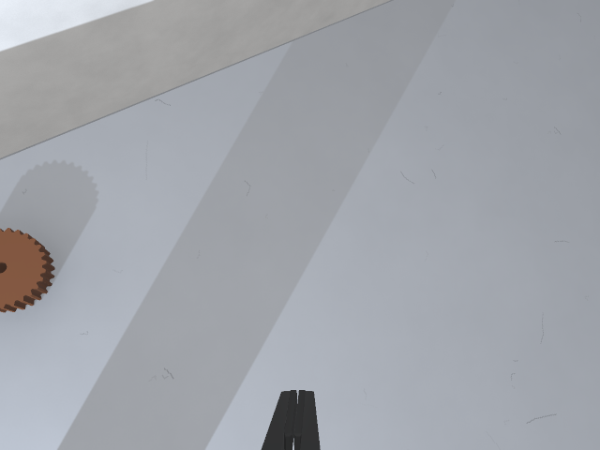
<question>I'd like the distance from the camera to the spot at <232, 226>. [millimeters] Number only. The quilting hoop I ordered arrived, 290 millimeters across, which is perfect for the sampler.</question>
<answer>338</answer>
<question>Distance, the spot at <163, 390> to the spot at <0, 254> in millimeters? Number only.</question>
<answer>117</answer>
